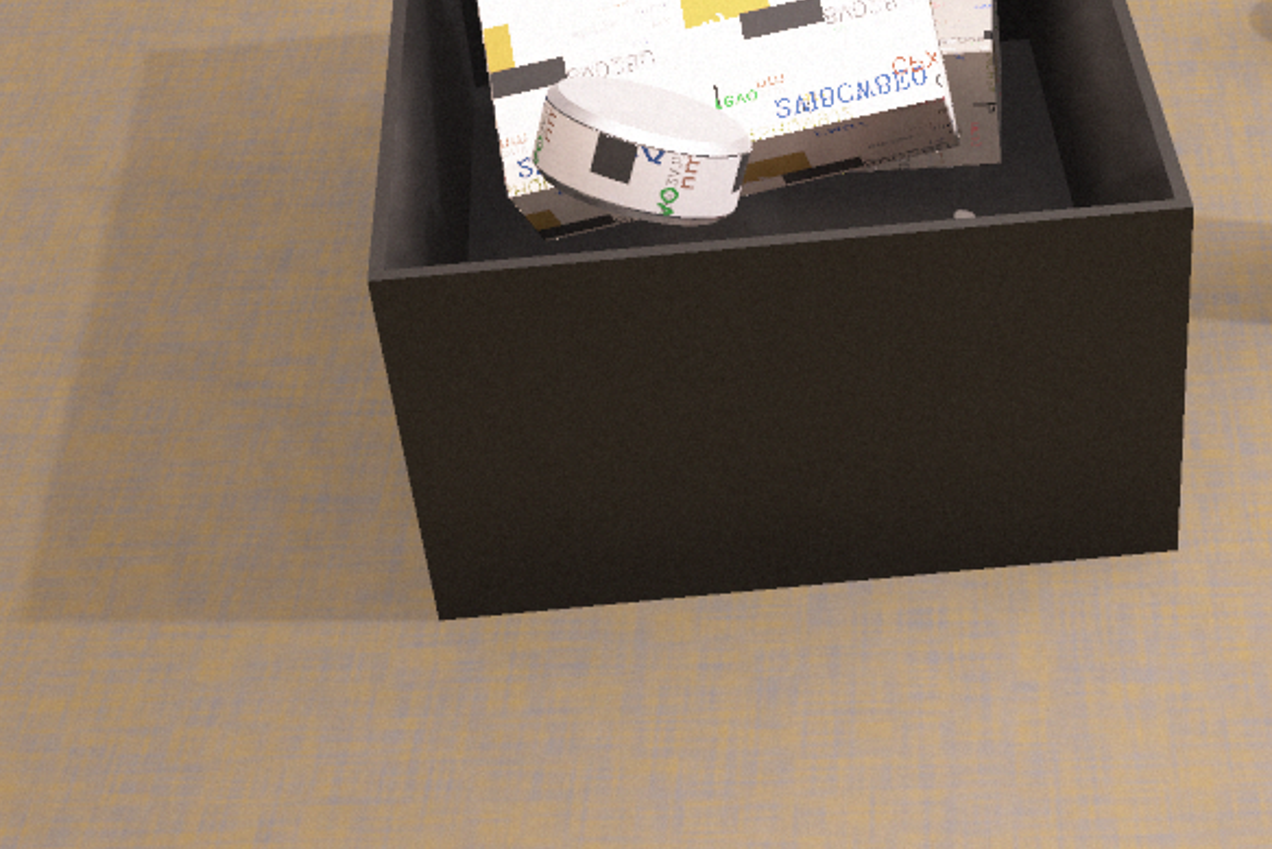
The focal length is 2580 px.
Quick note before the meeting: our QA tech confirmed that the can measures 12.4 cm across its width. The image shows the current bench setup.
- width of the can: 12.4 cm
